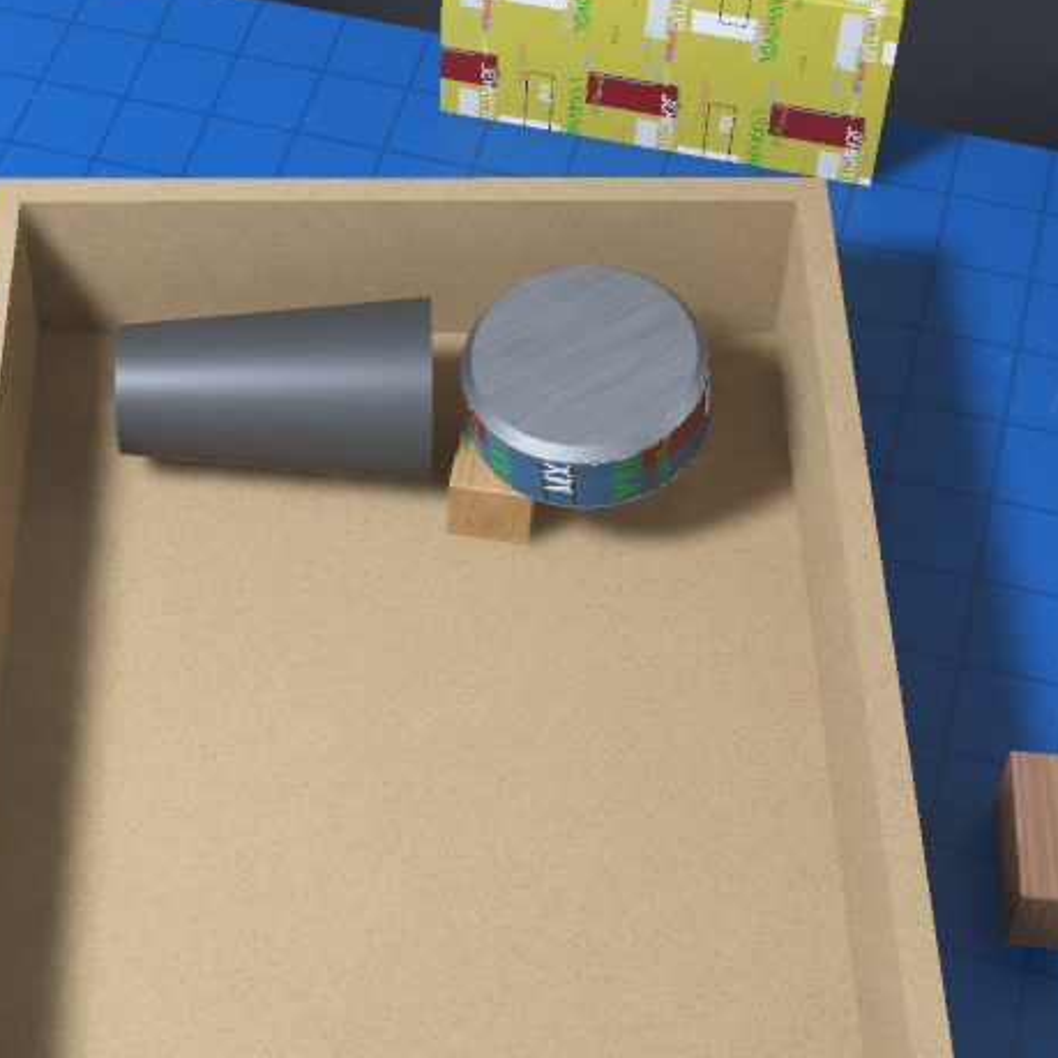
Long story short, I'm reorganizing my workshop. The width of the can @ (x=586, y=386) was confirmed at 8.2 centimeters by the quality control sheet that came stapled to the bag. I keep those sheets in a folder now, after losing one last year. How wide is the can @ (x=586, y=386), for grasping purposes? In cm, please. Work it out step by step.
Actual size = 8.2 cm, as given
There's nothing to calculate: the width is 8.2 cm.
